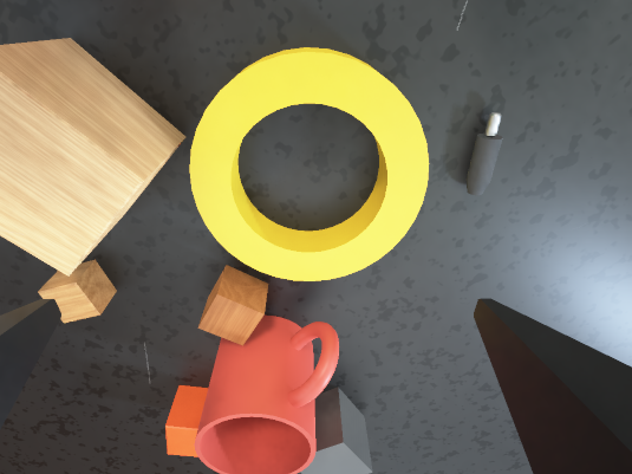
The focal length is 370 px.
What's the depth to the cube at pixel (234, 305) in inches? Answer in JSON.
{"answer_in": 8.4}
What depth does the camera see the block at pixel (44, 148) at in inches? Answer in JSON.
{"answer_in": 5.2}
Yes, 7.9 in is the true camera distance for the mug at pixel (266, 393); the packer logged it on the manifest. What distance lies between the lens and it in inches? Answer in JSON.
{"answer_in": 7.9}
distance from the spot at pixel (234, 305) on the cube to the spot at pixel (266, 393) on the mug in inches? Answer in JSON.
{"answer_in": 2}
